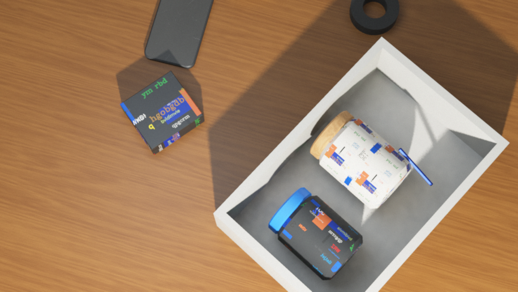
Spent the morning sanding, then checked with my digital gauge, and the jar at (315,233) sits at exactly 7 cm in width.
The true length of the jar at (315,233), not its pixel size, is 10 cm.
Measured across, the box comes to 7.9 cm.
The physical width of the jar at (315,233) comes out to 7 cm.
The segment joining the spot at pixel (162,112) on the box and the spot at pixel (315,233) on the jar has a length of 25.3 cm.
